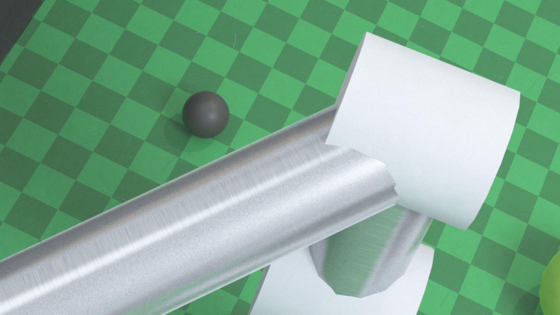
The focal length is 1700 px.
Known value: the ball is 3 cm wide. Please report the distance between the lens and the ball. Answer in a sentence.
Relative to the camera, the ball sits at a depth of 109 cm.
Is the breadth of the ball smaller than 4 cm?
Yes.
